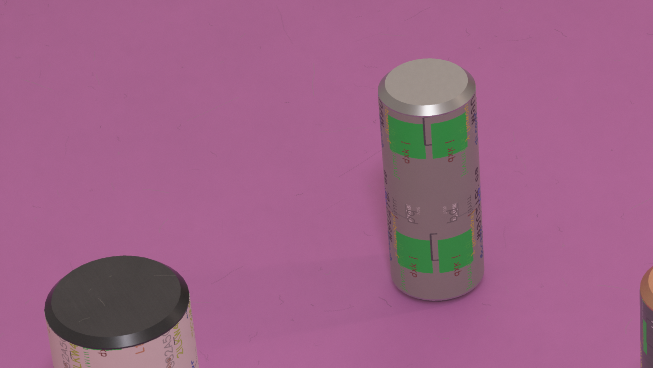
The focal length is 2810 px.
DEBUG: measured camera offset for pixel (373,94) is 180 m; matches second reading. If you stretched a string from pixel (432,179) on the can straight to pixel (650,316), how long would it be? around 20 cm
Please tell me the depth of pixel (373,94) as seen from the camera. I think there's been a mix-up: it looks like 175 cm, not 180 m.
